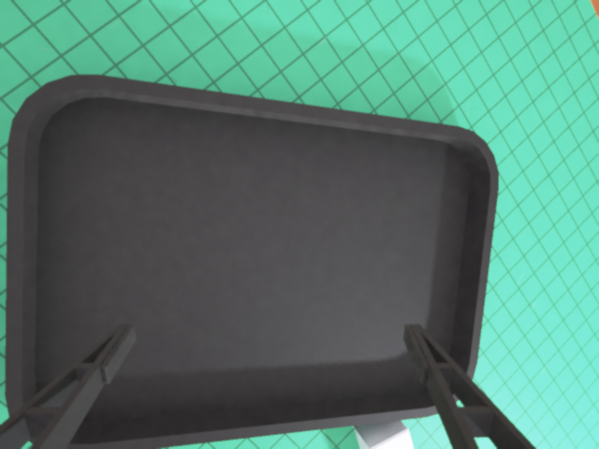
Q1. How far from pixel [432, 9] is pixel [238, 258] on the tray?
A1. 8.6 in

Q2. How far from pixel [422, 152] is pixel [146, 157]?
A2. 7.3 in

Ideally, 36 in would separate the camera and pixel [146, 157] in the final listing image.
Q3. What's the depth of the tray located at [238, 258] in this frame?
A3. 10.2 in

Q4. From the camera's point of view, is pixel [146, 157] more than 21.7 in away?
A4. no

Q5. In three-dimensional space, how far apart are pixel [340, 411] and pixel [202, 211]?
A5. 6.5 in

